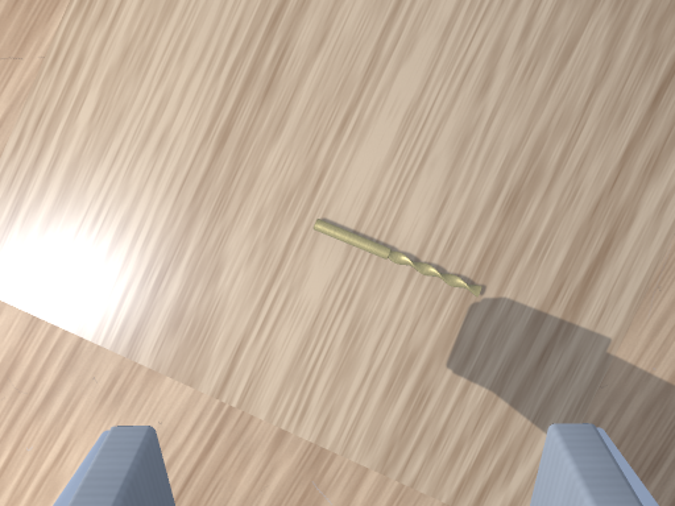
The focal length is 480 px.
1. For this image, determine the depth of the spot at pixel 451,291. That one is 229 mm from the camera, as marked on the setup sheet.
From what you told me, 229 mm.
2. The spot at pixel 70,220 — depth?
Depth: 227 mm.
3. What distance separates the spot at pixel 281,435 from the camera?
Depth: 232 mm.
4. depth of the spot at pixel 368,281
That's 229 mm.
